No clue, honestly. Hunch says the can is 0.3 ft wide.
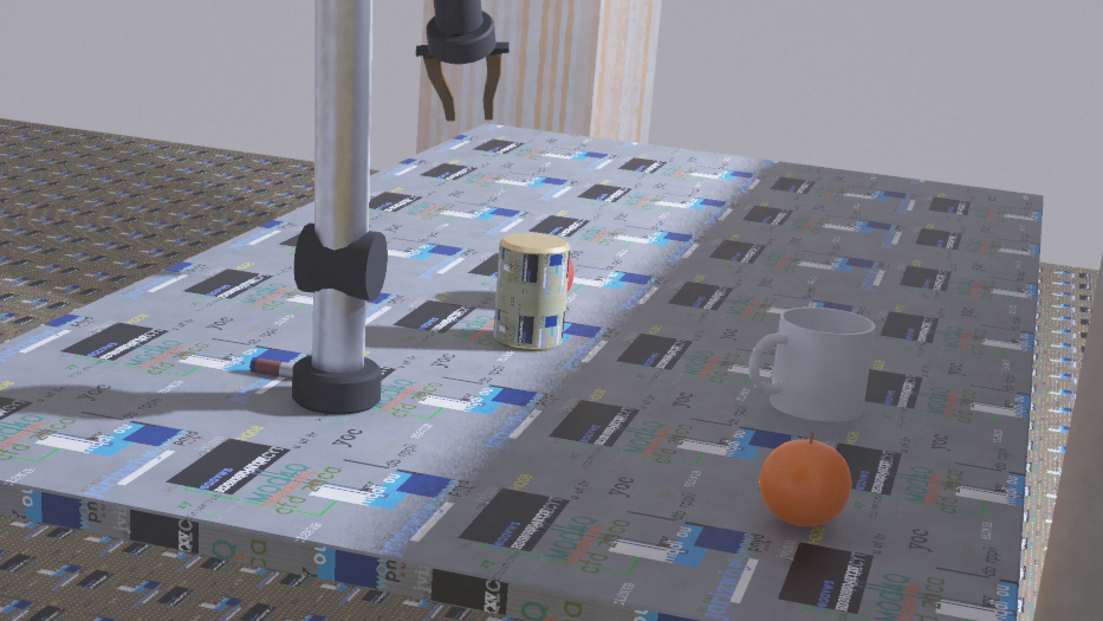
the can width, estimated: 0.2 ft.
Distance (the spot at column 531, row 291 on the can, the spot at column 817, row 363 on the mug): 1 ft.
